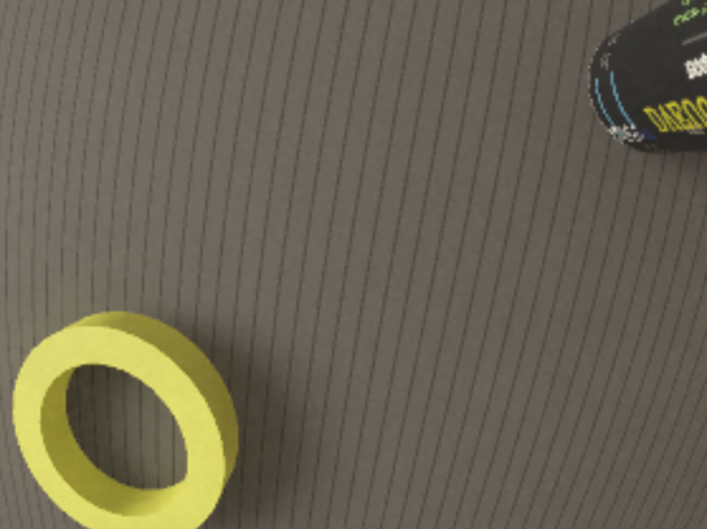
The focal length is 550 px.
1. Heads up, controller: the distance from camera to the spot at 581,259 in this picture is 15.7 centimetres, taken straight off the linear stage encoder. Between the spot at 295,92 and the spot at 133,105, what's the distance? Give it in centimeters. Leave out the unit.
5.2
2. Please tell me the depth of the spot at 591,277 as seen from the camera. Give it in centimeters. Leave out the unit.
15.8
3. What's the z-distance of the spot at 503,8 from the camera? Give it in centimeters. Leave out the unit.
14.7
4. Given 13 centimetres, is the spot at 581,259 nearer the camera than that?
no
